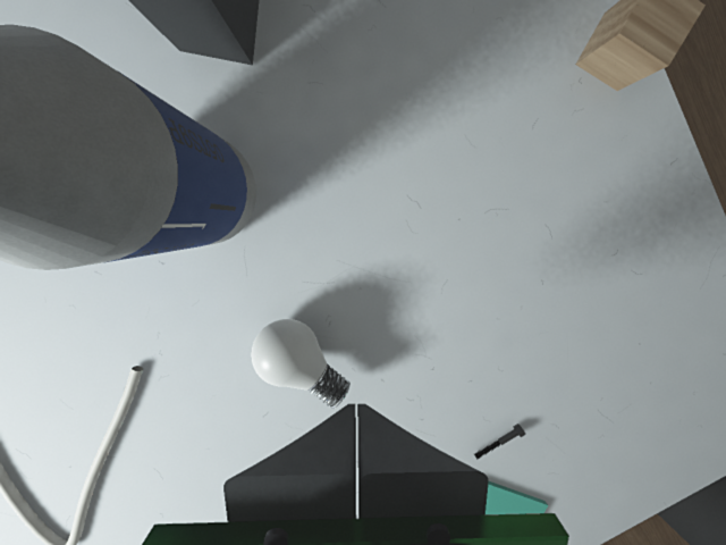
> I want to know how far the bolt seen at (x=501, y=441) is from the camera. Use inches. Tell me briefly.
It's about 7.4 in away.
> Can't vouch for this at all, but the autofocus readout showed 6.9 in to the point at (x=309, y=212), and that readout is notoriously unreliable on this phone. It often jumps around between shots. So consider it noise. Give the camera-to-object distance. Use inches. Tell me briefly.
Maybe 6.5 in.
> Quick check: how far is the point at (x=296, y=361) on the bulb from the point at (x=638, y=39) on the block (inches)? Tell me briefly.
8.1 in or so.
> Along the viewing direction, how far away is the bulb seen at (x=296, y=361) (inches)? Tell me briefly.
Close to 5.8 in.
